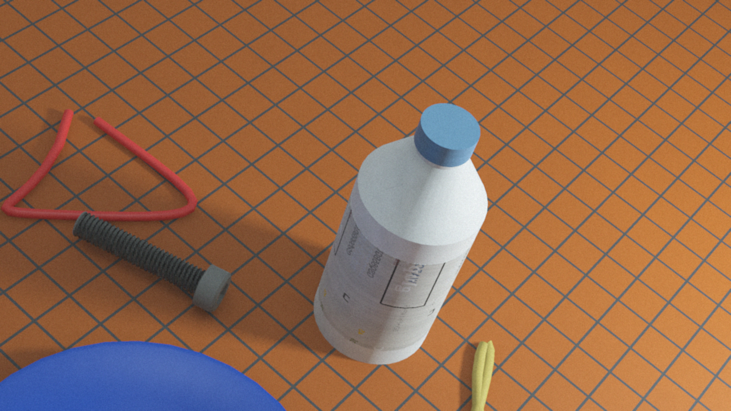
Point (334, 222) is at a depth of 75 centimetres.
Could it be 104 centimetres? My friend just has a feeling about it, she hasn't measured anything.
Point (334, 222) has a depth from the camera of 75 centimetres.
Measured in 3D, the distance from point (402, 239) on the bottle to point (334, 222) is 15 centimetres.
